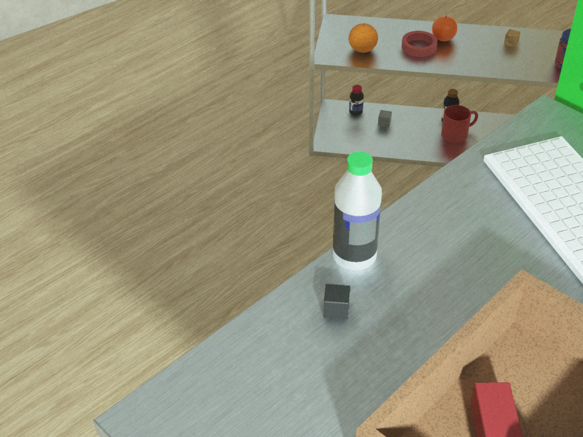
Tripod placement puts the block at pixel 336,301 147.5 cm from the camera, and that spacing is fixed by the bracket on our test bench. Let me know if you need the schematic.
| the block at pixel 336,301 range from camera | 147.5 cm |
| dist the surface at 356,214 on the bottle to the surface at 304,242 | 190.7 cm |
